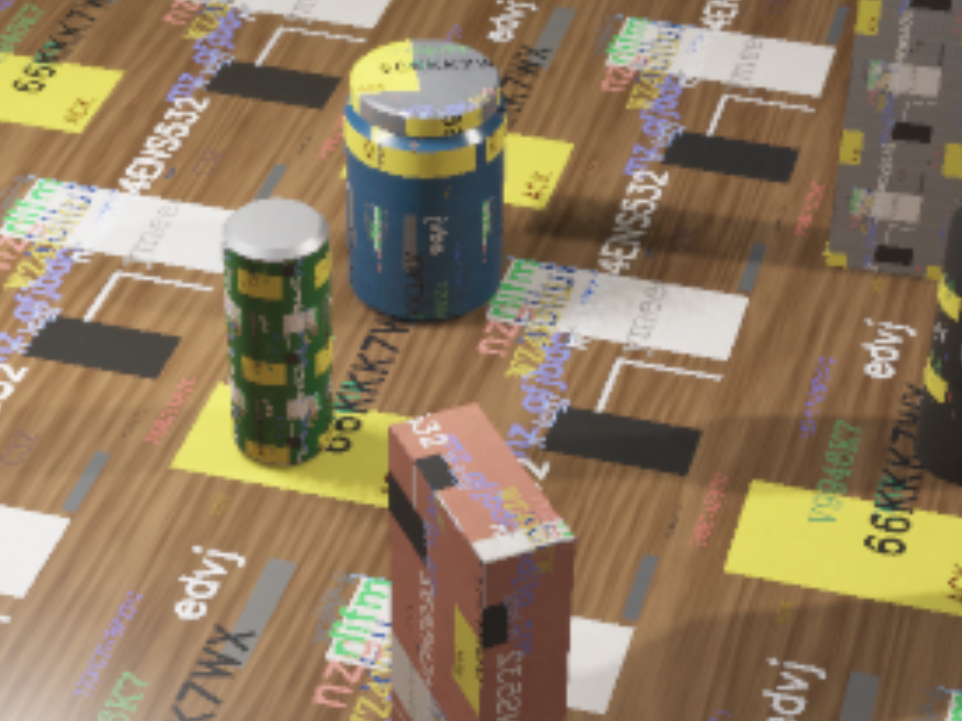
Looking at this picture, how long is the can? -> Around 0.14 m long.
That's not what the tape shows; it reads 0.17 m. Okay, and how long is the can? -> Based on your figure, 0.17 m.
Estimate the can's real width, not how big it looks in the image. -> 0.06 m wide.
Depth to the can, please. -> It's 1.62 m away.
